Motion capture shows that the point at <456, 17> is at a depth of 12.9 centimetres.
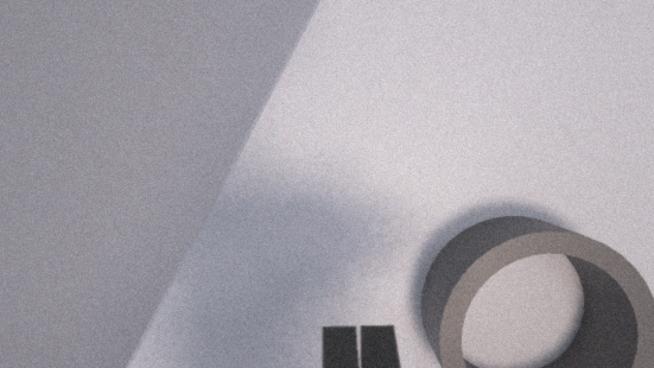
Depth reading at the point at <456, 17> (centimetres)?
12.9 centimetres
